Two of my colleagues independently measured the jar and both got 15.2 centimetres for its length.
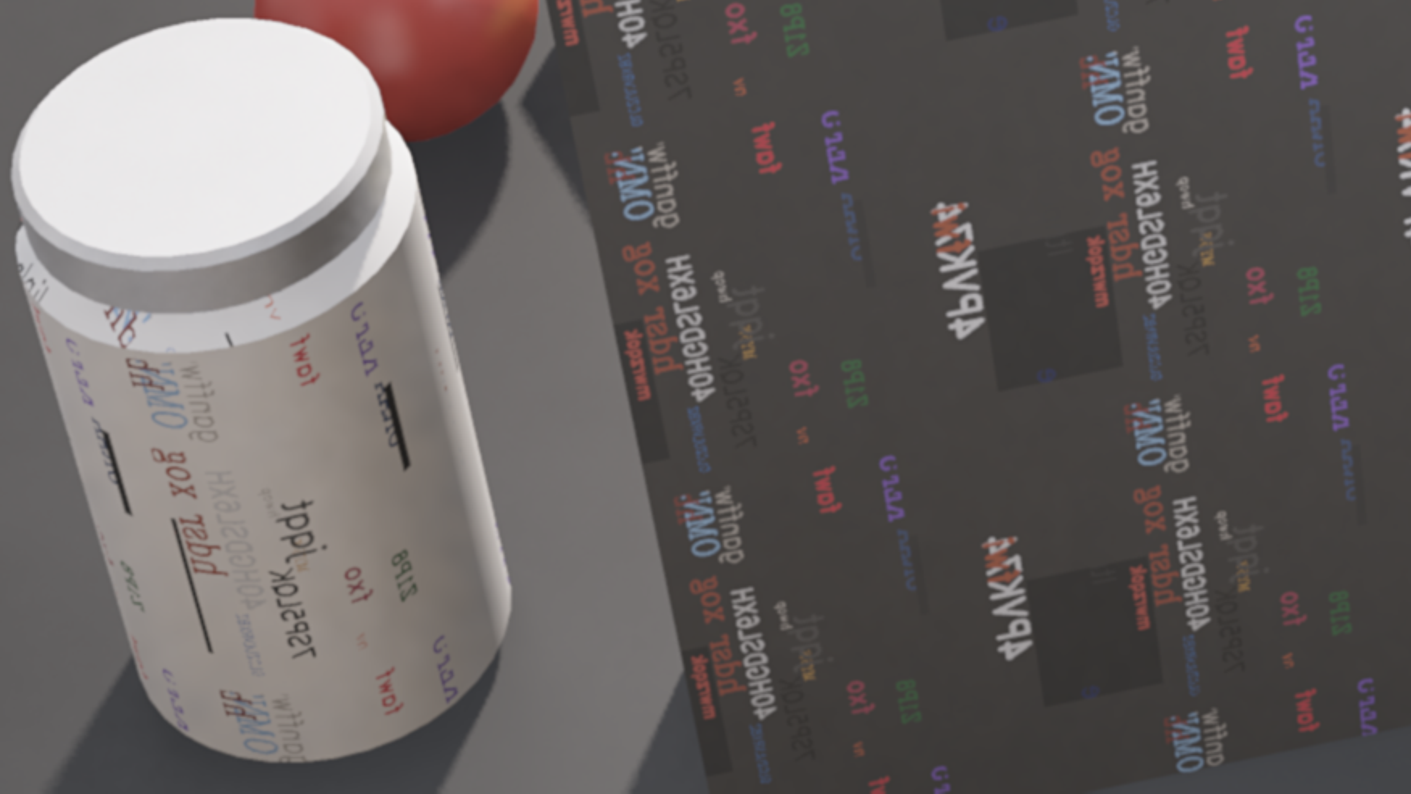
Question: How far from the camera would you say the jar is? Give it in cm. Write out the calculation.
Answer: Actual span = 15.2 cm (from the question)
Edge pixels: (168, 27), (349, 754)
Apparent span = √((349 − 168)² + (754 − 27)²) = 749 px
Focal length ≈ 5780 px
Depth = focal length × actual span ÷ apparent span = 5780 × 15.2 ÷ 749 = 117.3 cm
